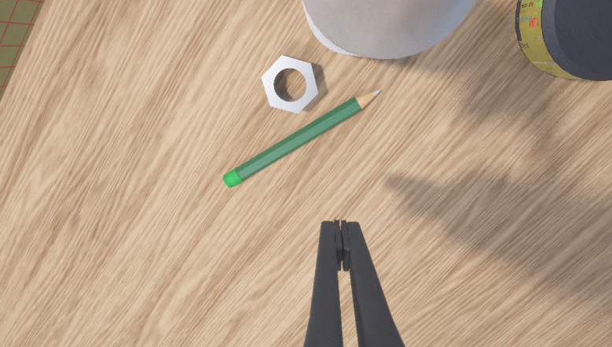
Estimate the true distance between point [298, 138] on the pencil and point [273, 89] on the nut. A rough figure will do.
About 4 centimetres.
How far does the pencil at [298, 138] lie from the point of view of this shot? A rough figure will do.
About 24 centimetres.
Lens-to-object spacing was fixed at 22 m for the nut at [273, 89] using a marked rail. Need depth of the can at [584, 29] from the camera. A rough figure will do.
About 18 centimetres.
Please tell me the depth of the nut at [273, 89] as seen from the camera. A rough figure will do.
About 22 centimetres, going by the photo. Is 22 m a typo?
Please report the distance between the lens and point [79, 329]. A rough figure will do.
About 31 centimetres.
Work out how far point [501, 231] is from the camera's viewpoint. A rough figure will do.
About 27 centimetres.
